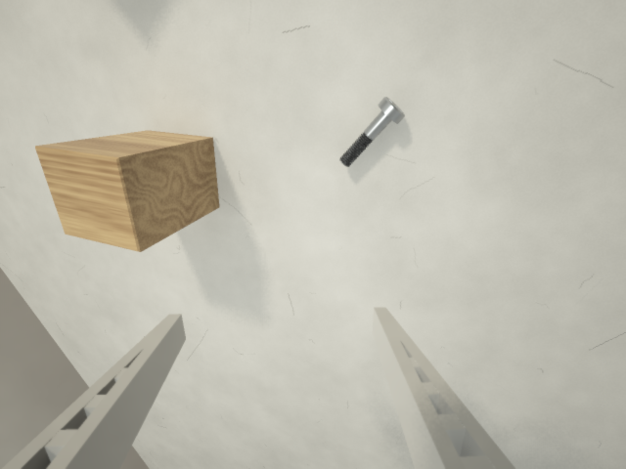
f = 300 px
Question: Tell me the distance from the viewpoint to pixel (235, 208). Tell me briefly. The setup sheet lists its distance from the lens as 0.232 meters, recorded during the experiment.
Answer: It's 0.232 meters, as stated.

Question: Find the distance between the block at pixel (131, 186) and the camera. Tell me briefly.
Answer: The camera is 0.156 meters from the block at pixel (131, 186).

